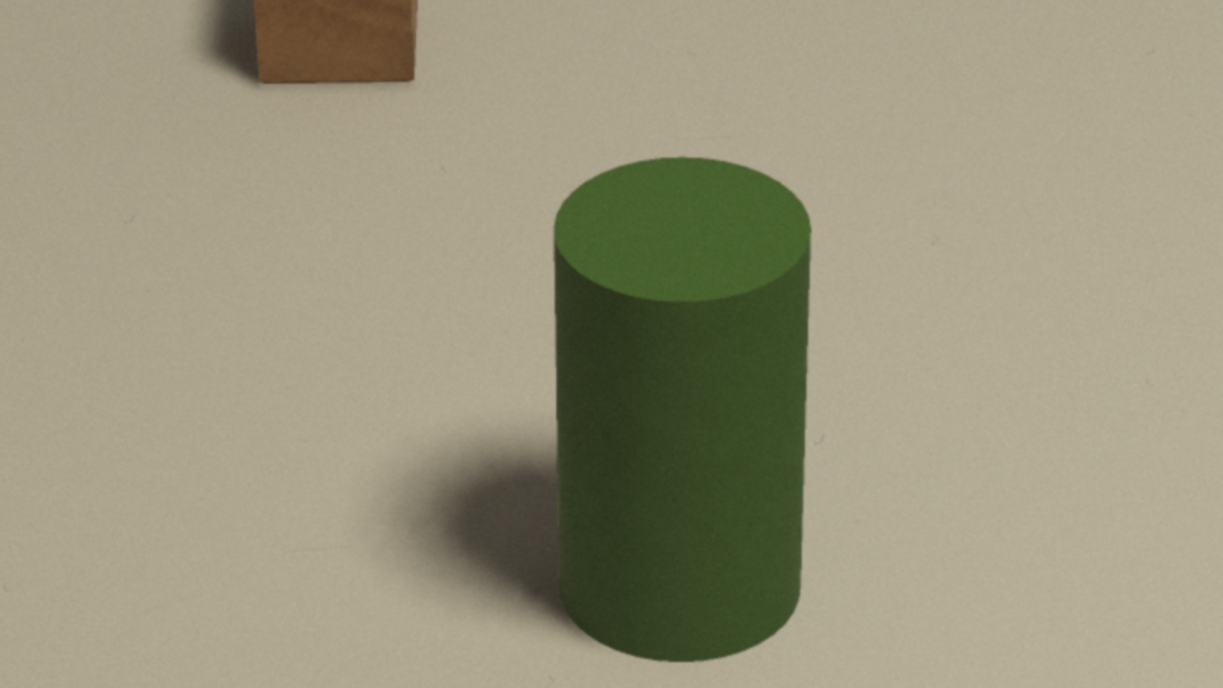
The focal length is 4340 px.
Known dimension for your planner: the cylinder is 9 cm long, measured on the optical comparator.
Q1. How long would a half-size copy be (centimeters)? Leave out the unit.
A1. 4.5

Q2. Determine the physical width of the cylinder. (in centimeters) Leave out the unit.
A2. 4.4

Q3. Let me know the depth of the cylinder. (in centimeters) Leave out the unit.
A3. 74.2

